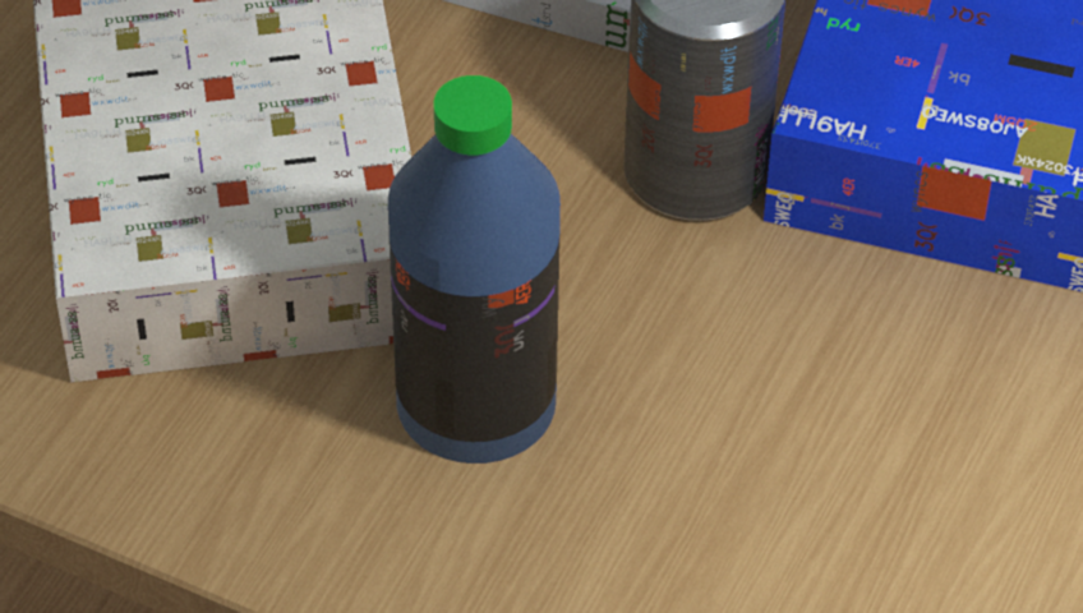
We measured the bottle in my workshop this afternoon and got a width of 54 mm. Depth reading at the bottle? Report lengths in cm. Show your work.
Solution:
Physical size ≈ 5.4 cm (from the question)
Edge pixels: (391, 269), (558, 269)
Size in the image = 558 - 391 = 167 px
Focal length ≈ 3000 px
Distance = focal length · physical size / size in the image = 3000 · 5.4 / 167 = 97.0 cm
